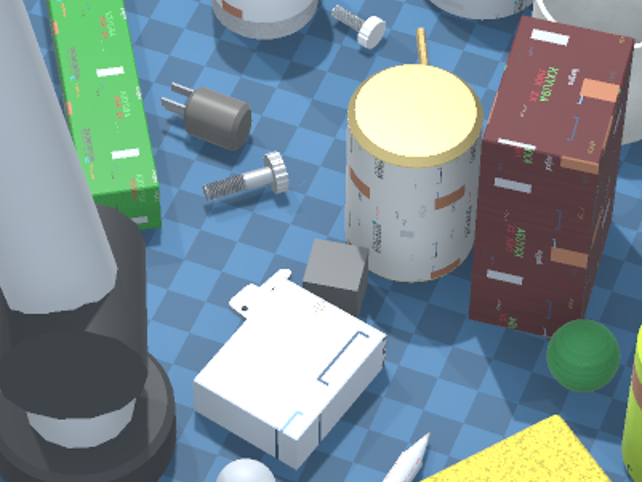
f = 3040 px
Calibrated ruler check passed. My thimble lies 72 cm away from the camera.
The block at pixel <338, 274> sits 168 cm from the camera.
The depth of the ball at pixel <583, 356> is 164 cm.
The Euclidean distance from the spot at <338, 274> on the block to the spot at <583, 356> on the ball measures 14 cm.
